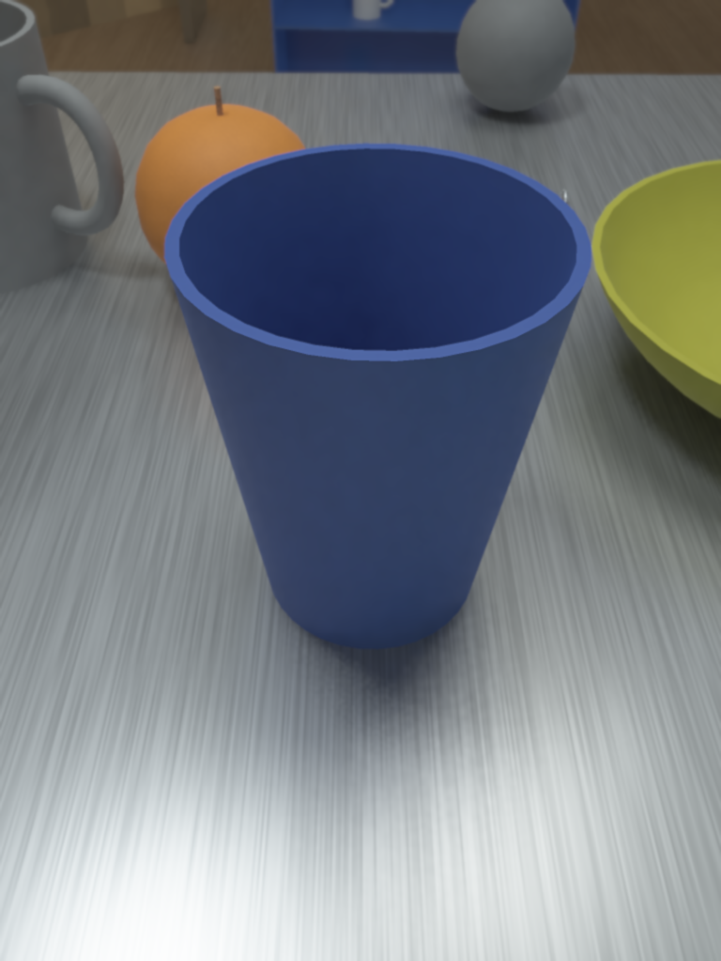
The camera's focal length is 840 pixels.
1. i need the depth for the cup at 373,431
Depth: 162 mm.
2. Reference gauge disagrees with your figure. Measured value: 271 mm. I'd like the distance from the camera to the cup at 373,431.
The camera is 271 mm from the cup at 373,431.
